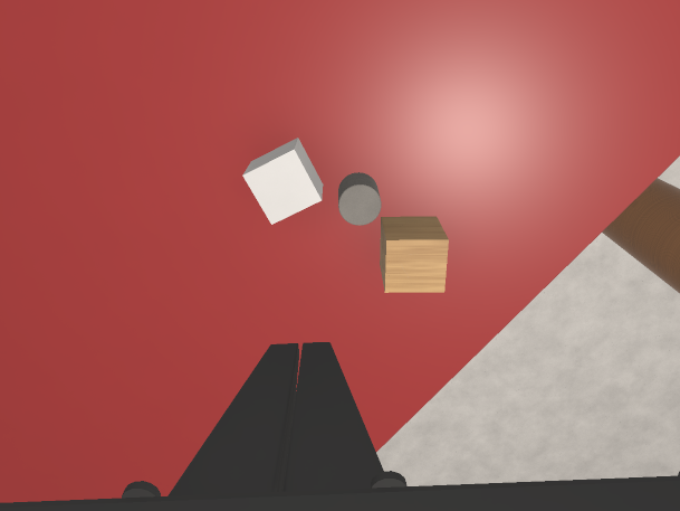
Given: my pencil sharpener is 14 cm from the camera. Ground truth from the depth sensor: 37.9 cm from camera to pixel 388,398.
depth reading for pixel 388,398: 37.9 cm
